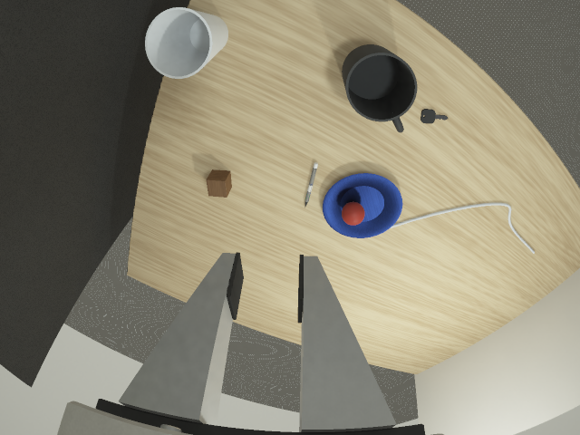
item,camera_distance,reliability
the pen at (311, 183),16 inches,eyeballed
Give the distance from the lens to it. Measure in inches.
20.3 inches
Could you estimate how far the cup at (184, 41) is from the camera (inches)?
14.3 inches
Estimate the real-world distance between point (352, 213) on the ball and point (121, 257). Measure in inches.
85.5 inches
